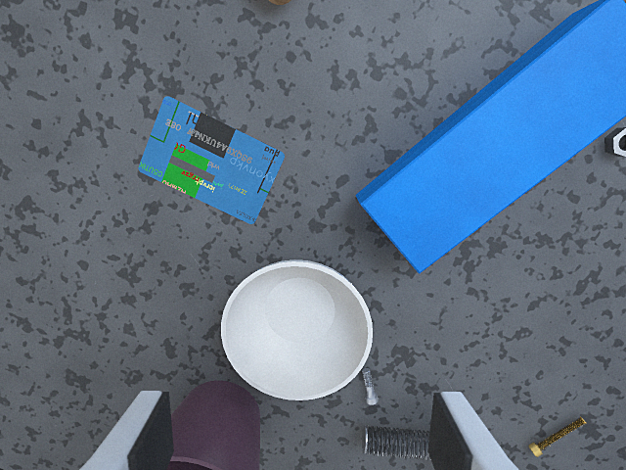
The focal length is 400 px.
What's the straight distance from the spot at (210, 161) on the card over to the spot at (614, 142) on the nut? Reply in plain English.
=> approx 25.7 cm
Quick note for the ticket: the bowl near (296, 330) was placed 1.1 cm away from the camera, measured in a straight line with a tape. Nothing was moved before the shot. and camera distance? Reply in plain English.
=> It looks closer to 28.9 cm, so I'd double-check that 1.1 cm.
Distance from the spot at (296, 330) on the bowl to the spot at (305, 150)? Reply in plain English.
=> 12.8 cm
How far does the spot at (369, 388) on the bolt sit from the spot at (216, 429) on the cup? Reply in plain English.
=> Straight line: 11.3 cm.
